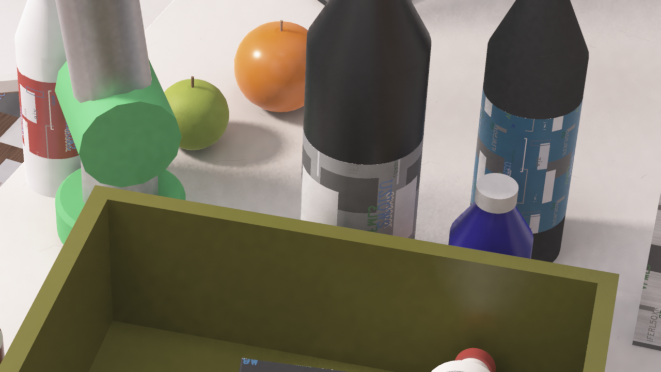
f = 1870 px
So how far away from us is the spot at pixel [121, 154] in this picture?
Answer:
The spot at pixel [121, 154] is at a depth of 140 cm.
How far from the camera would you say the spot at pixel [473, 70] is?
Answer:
The spot at pixel [473, 70] is at a depth of 170 cm.
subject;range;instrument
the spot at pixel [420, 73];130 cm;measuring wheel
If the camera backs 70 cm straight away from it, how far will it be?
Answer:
That comes to 200 cm.
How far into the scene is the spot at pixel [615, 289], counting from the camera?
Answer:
The camera depth at the spot at pixel [615, 289] is 128 cm.
